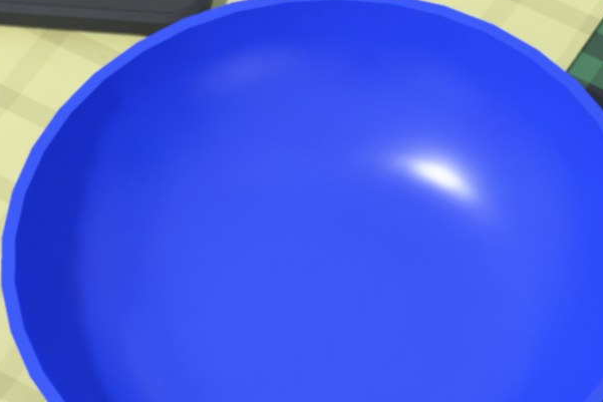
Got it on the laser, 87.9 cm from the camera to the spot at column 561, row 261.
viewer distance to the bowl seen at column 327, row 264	89.5 cm
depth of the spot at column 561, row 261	87.9 cm
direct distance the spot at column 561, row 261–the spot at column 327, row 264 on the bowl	7 cm
